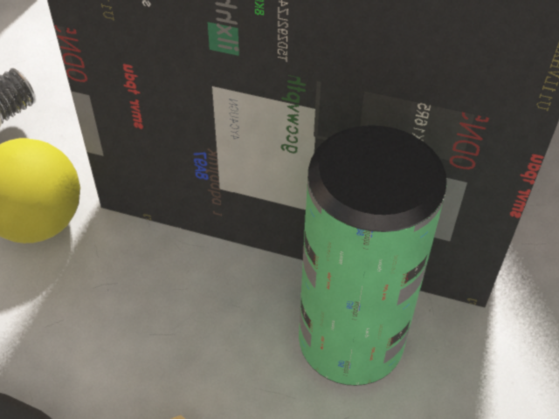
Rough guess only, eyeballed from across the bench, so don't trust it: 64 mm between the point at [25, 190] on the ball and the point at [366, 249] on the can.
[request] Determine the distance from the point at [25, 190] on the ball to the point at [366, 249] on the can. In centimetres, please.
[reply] From the point at [25, 190] on the ball to the point at [366, 249] on the can it is 19.3 cm.
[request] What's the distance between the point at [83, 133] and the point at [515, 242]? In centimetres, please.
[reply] In the real scene, the point at [83, 133] and the point at [515, 242] are separated by 24.1 cm, point to point.
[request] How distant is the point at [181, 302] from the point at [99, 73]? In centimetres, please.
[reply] The segment joining the point at [99, 73] and the point at [181, 302] has a length of 12.8 cm.
